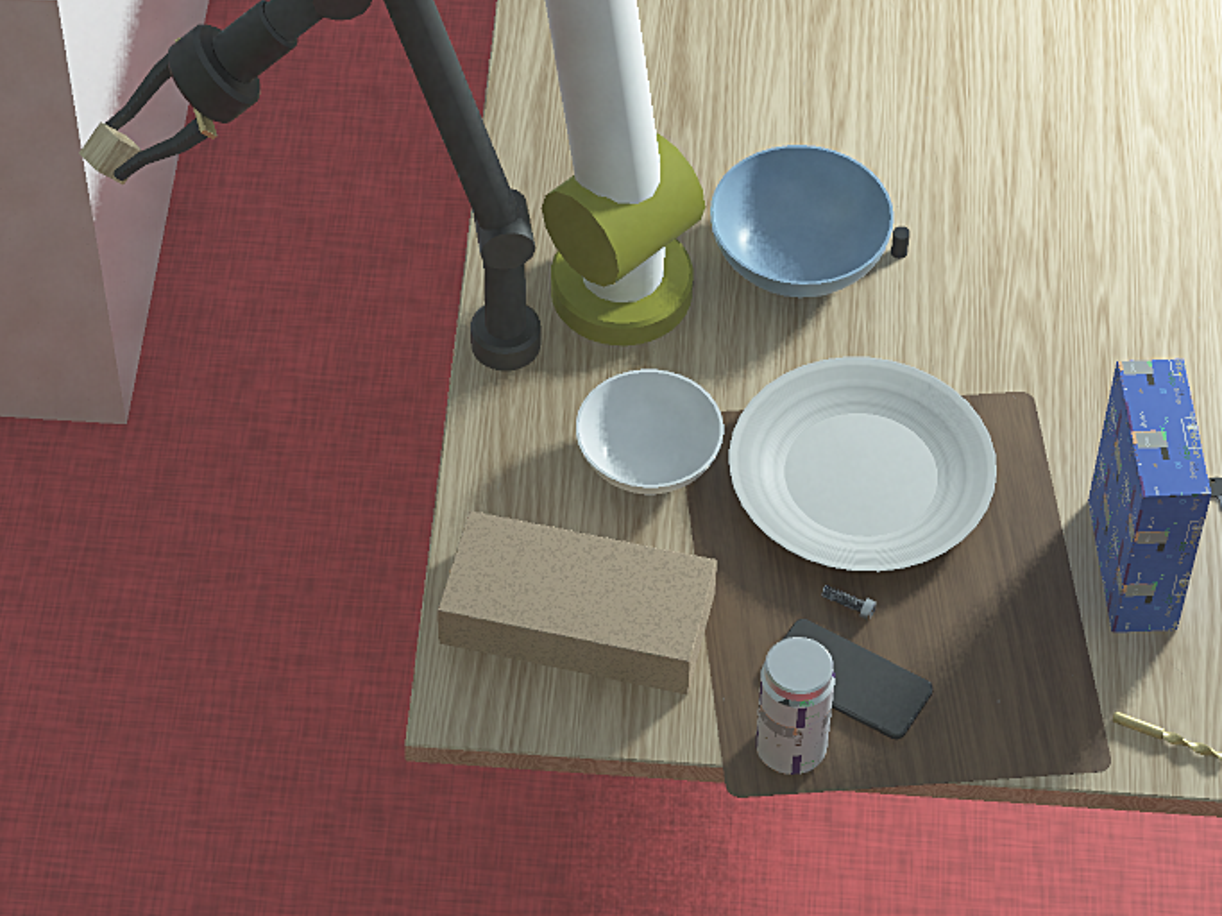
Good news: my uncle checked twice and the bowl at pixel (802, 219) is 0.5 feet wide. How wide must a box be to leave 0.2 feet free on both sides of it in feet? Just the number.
0.9
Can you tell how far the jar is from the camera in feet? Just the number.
8.4
